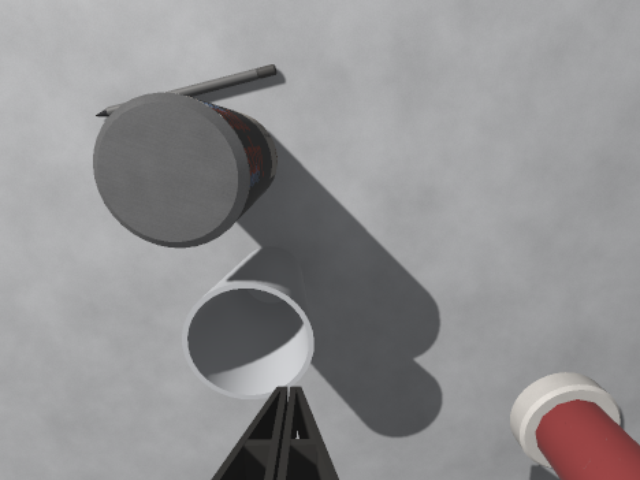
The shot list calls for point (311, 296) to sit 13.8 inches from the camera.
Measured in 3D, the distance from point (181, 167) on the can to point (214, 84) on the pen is 4.9 inches.
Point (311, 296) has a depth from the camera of 11.9 inches.
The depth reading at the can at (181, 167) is 6.1 inches.
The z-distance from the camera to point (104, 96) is 10.3 inches.
